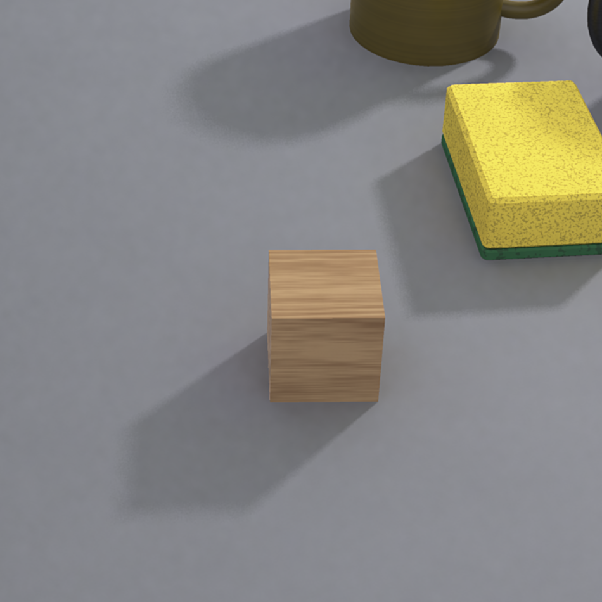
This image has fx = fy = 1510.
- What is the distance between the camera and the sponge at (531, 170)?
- roughly 693mm
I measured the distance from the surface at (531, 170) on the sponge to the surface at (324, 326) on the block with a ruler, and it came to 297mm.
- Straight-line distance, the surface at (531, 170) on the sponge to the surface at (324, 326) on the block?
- 297mm
